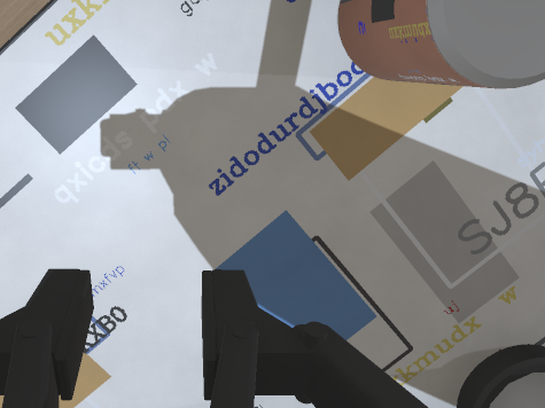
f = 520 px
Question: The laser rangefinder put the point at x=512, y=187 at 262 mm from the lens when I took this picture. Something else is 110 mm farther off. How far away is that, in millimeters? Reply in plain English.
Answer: That would be 372 mm.

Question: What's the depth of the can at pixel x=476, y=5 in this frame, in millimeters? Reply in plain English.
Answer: The can at pixel x=476, y=5 has a depth from the camera of 152 mm.

